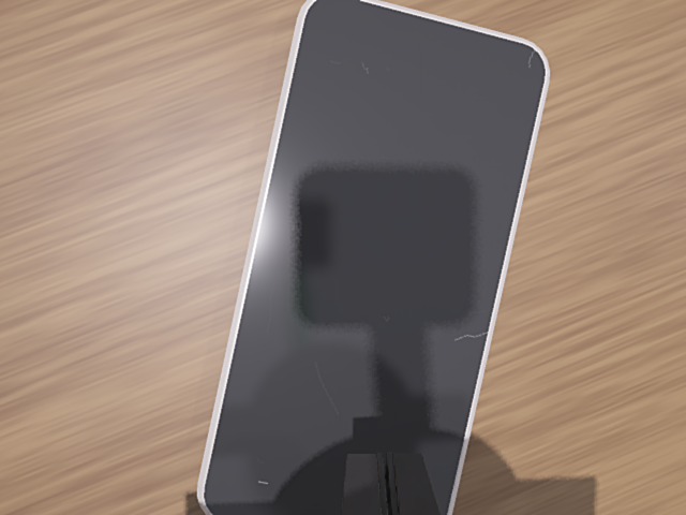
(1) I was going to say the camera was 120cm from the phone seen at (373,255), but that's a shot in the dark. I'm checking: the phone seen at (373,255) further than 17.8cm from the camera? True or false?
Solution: false
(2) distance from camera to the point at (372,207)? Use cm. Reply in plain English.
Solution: Close to 14.6cm.
